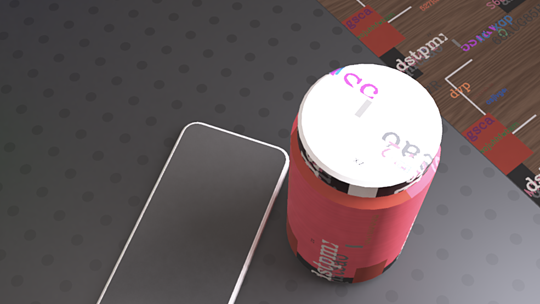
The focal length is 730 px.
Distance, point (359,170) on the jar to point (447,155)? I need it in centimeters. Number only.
17.5
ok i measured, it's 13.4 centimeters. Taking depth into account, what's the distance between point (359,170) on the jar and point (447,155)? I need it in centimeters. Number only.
13.4
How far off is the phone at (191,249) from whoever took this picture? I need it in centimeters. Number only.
34.6
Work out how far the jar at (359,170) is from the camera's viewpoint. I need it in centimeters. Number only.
25.8
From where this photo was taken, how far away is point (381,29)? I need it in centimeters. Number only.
105.9
